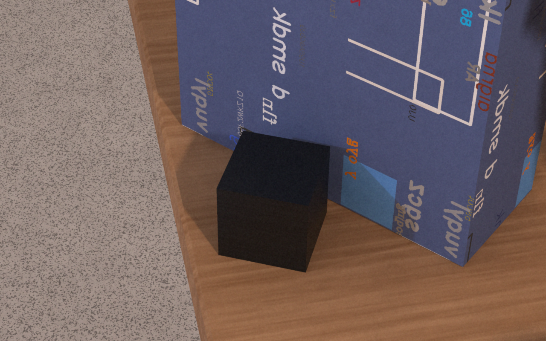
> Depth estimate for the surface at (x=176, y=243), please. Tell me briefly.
The distance from the camera to the surface at (x=176, y=243) is 179.1cm.
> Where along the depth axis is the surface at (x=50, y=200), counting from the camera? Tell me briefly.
The camera sees the surface at (x=50, y=200) at a depth of 186cm.
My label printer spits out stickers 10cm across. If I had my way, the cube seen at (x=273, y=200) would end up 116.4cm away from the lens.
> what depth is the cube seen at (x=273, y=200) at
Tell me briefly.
The cube seen at (x=273, y=200) is at a depth of 48.9cm.
